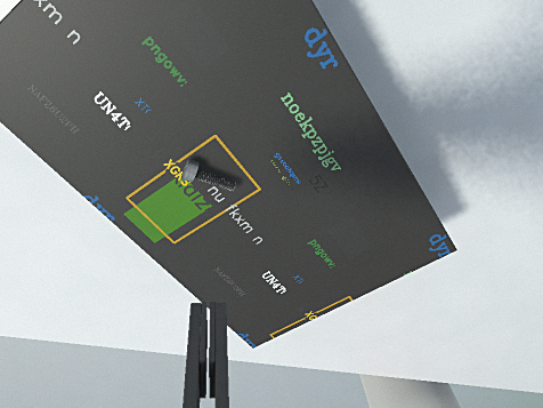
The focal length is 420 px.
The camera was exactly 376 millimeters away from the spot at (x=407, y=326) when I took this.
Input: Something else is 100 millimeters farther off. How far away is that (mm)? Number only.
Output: 476
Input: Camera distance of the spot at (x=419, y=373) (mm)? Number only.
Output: 415
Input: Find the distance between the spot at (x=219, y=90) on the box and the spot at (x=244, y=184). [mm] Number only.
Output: 53
